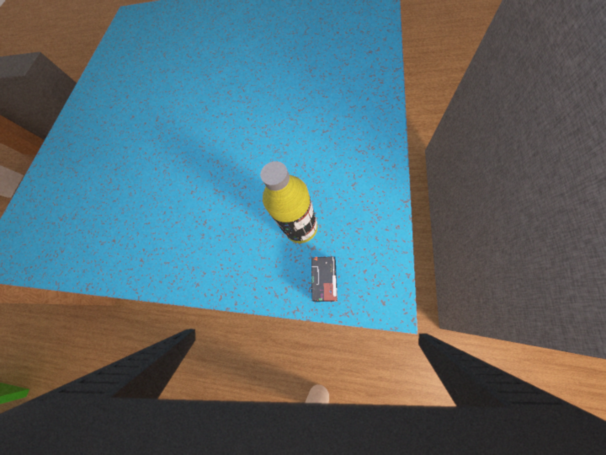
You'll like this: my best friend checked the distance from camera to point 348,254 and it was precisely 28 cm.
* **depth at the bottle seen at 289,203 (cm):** 20.3
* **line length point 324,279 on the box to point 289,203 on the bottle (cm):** 9.5
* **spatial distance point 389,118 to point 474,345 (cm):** 76.9
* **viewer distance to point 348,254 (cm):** 28
